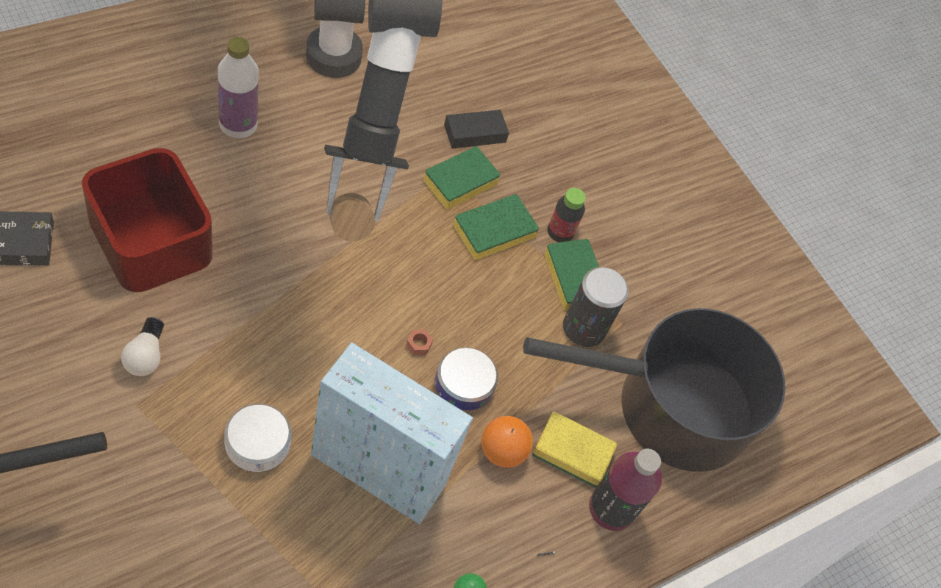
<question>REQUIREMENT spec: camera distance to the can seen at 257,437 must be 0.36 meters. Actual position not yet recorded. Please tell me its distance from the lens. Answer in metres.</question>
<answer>1.46 meters.</answer>
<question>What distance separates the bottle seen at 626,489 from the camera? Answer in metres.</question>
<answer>1.42 meters.</answer>
